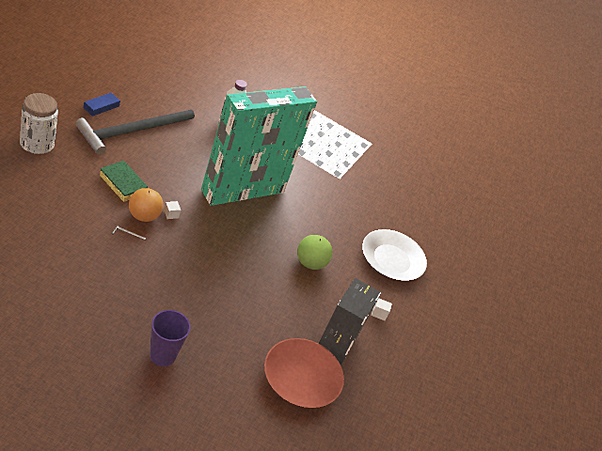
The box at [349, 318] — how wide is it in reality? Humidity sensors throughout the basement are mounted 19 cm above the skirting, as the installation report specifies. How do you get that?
Distance ≈ 170.2 cm
Edge pixels: (333, 313), (361, 328)
Size in the image = √((361 − 333)² + (328 − 313)²) = 32 px
Focal length ≈ 840 px
Actual size = distance × size in the image ÷ focal length = 170.2 × 32 ÷ 840 = 6.5 cm
